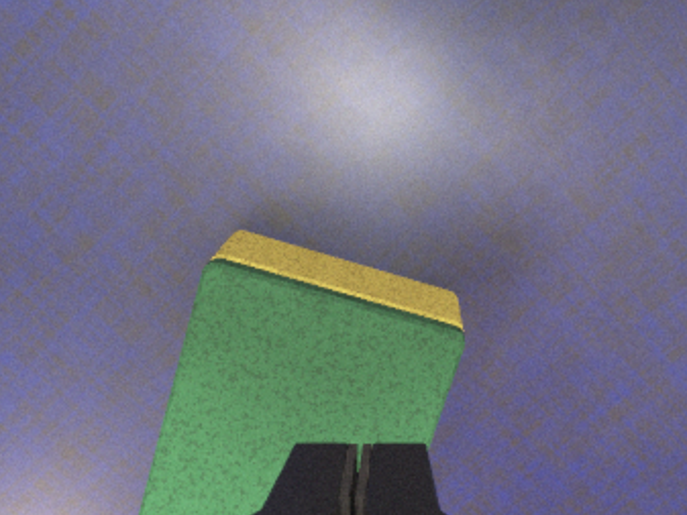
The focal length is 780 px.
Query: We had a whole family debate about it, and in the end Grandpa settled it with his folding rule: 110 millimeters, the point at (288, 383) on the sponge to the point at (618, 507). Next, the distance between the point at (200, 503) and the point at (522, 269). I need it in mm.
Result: 100 mm
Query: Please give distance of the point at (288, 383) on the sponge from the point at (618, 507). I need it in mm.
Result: 110 mm
